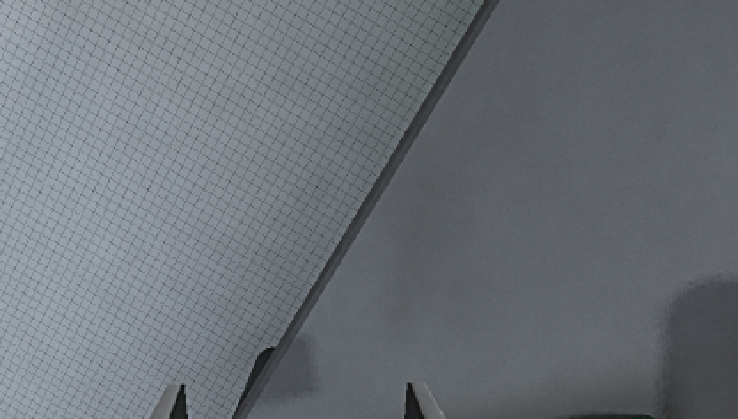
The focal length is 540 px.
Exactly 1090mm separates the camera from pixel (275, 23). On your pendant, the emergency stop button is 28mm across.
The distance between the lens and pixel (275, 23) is 1090mm.
